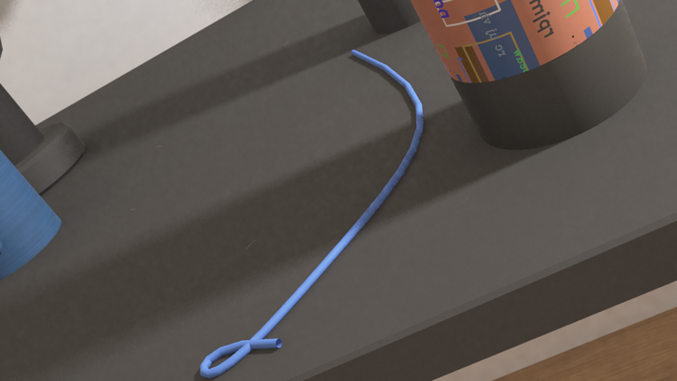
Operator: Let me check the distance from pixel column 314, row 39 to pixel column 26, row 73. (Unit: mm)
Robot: ~591 mm
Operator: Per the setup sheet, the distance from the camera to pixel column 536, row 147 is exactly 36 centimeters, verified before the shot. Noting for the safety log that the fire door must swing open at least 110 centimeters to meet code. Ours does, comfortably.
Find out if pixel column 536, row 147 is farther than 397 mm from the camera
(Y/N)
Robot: N
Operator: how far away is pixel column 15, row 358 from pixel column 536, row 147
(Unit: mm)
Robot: ~343 mm
